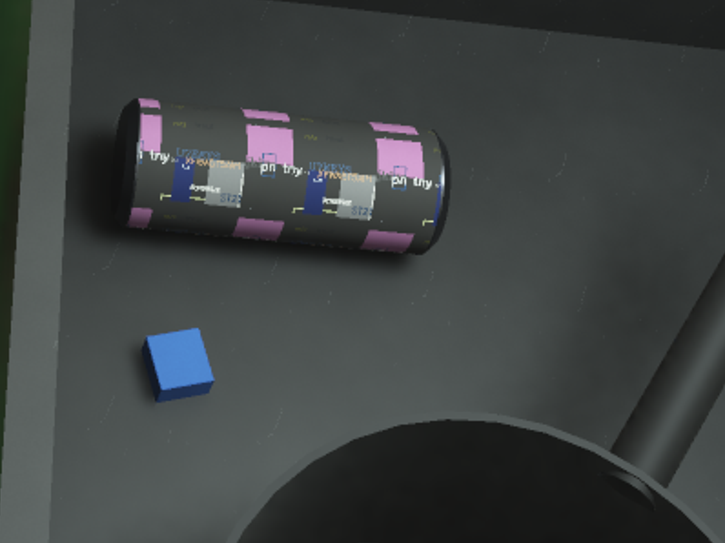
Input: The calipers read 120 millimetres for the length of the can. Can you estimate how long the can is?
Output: 120 millimetres
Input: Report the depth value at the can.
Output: 638 millimetres
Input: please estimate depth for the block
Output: 625 millimetres
